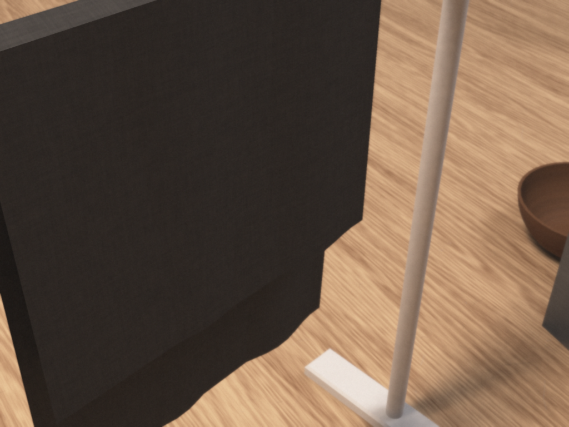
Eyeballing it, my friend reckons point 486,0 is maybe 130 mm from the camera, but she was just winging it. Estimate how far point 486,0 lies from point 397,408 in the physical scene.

886 mm

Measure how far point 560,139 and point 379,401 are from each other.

483 mm

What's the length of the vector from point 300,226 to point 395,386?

247 mm

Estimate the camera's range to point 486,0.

1304 mm

